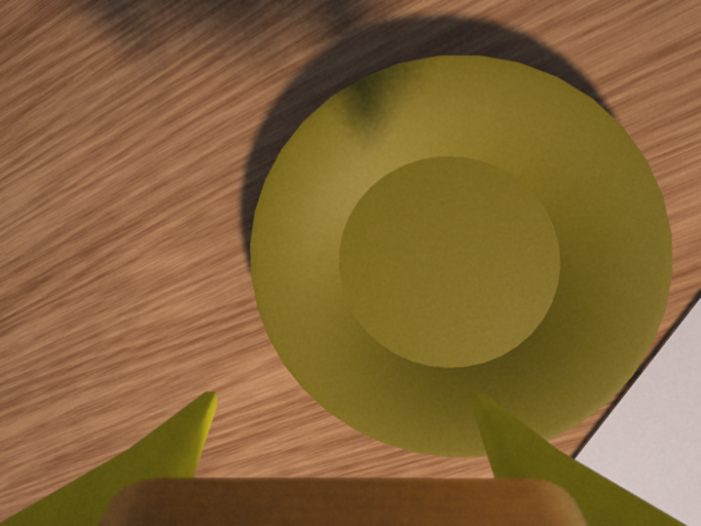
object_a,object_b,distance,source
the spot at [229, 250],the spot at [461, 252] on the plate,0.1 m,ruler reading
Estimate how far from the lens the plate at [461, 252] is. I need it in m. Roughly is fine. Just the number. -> 0.2
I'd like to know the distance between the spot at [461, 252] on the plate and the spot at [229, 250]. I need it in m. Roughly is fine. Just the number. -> 0.1
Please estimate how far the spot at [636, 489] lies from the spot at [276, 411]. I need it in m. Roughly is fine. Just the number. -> 0.16
